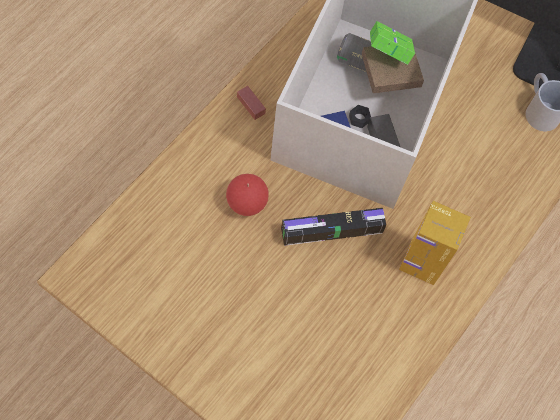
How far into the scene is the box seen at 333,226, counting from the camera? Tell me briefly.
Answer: The depth of the box seen at 333,226 is 1.64 meters.
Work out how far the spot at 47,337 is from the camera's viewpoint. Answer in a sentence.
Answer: Relative to the camera, the spot at 47,337 sits at a depth of 2.38 meters.
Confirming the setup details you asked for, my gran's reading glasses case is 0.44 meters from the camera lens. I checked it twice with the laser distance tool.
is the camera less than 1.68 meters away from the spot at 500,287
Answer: No.
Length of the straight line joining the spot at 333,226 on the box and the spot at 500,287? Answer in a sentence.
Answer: The spot at 333,226 on the box and the spot at 500,287 are 1.05 meters apart.
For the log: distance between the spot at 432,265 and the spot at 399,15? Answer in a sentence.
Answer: In the real scene, the spot at 432,265 and the spot at 399,15 are separated by 0.54 meters, point to point.
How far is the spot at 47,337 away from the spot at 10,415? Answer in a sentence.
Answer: Measured point to point, the spot at 47,337 and the spot at 10,415 are 0.22 meters apart.
